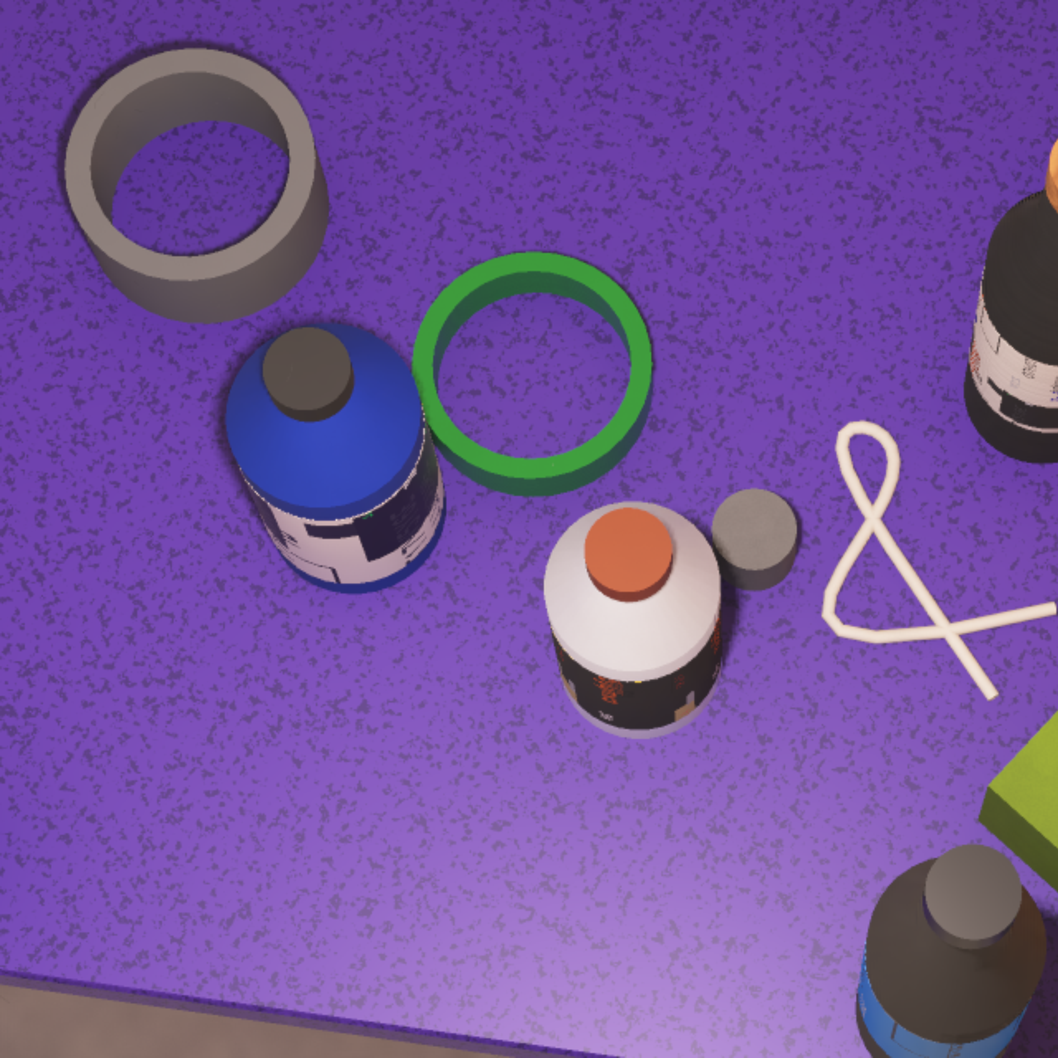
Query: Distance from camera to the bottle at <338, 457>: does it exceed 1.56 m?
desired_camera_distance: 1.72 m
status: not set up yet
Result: No
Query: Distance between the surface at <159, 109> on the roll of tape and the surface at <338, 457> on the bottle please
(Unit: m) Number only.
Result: 0.23
